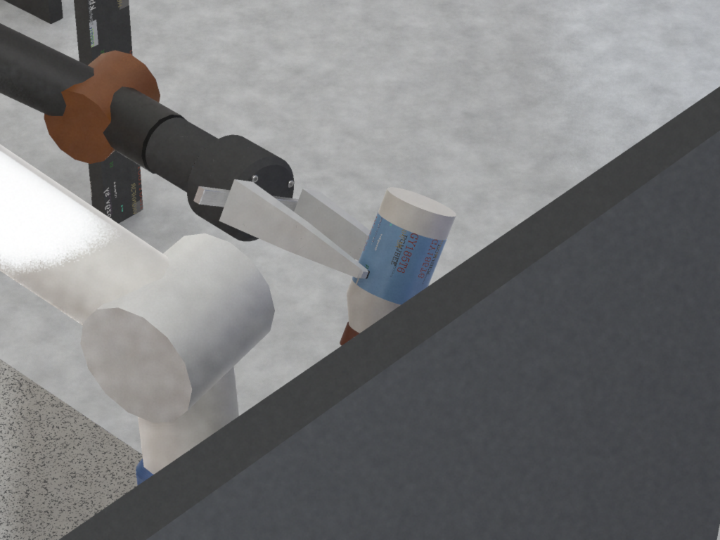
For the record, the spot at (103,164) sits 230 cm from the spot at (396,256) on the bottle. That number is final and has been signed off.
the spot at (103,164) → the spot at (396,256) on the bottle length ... 230 cm
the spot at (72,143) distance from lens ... 146 cm
